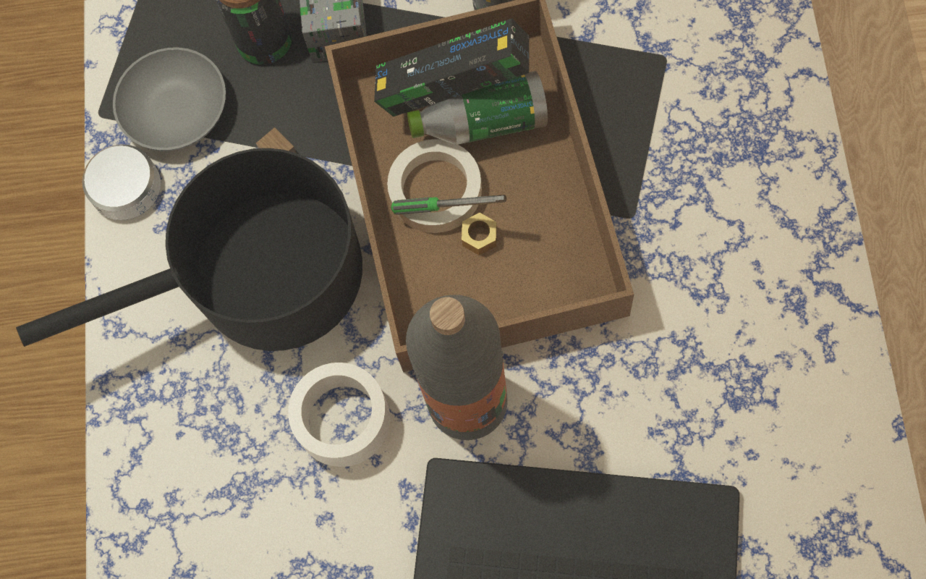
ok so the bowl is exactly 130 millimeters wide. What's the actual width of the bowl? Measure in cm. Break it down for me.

Physical size = 13.0 cm (your figure)
Answer: 13.0 cm
